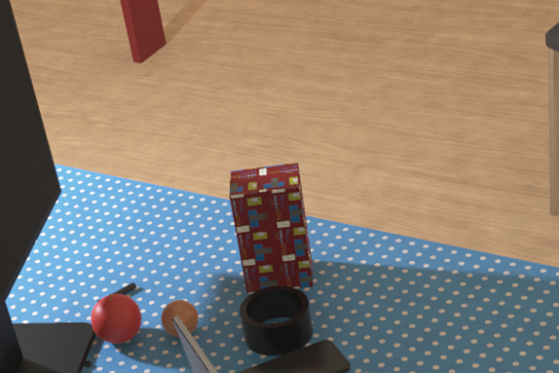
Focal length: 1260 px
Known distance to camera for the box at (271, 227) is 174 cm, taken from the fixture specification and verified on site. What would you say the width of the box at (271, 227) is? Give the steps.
Depth = 174.0 cm (your figure)
Endpoints: (236, 233), (306, 224)
Apparent span = √((306 - 236)² + (233 - 224)²) = 71 px
Actual span = depth × apparent span / focal length = 174.0 × 71 / 1260 = 9.8 cm
